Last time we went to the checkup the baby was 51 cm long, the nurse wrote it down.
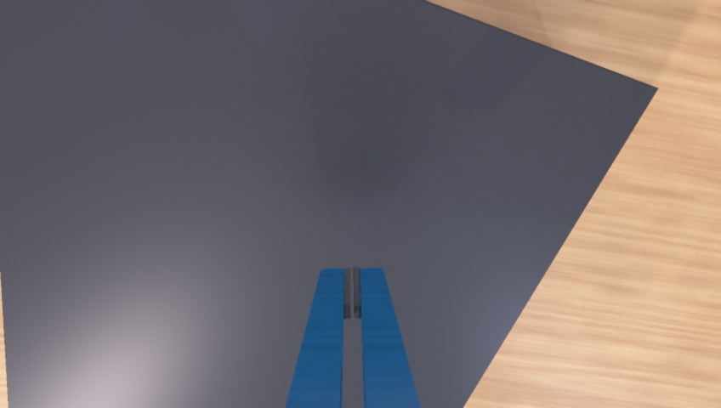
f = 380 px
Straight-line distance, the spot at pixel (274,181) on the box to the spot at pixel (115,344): 11 cm.
